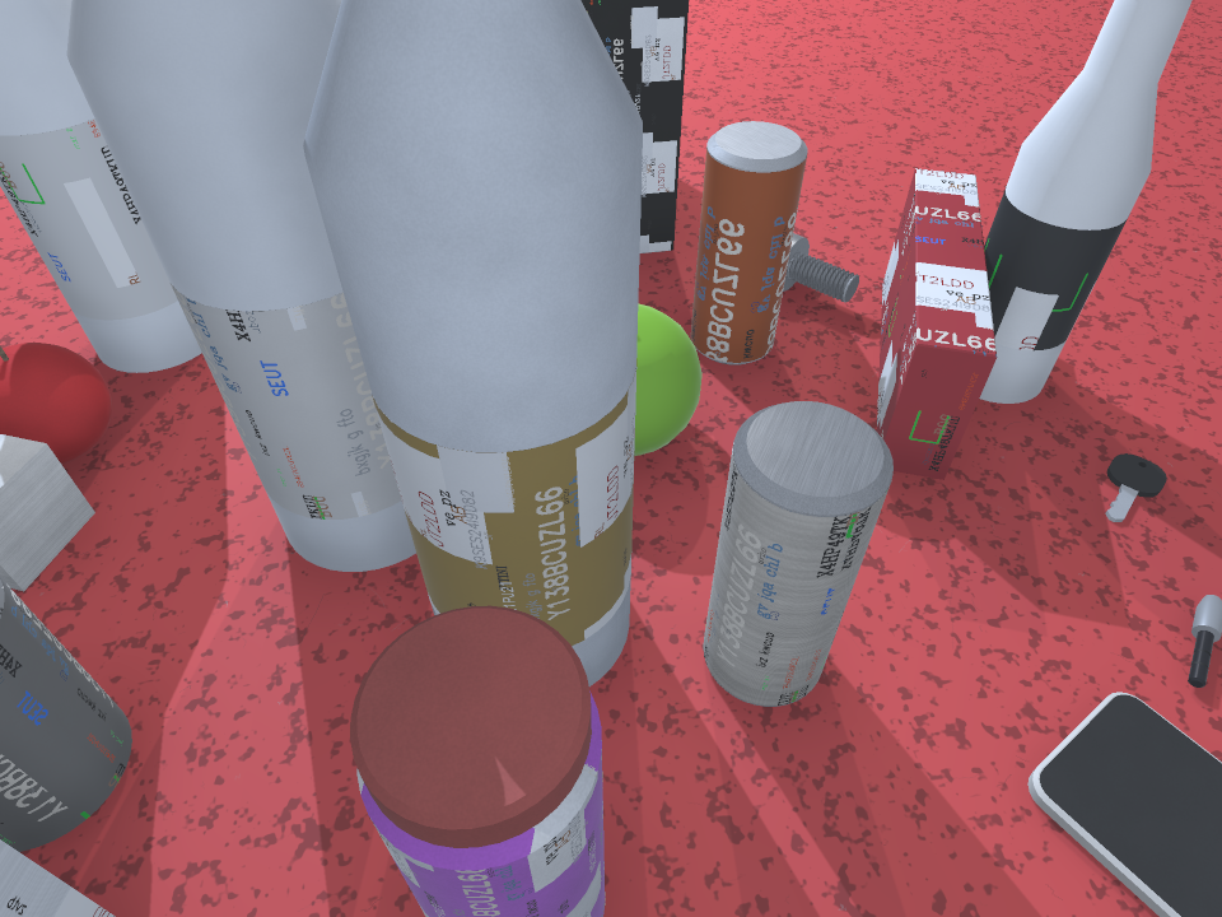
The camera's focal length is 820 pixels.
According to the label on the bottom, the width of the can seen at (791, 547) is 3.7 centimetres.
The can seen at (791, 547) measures 3.7 centimetres across.
